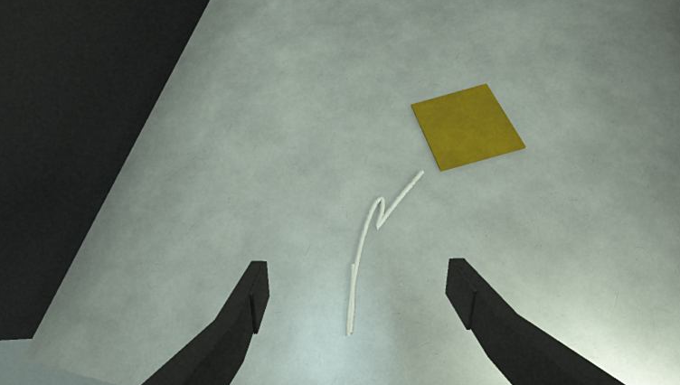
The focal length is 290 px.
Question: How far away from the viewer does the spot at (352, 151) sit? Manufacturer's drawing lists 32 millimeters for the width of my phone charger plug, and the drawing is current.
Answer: 393 millimeters

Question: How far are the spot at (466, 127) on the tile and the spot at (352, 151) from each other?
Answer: 151 millimeters

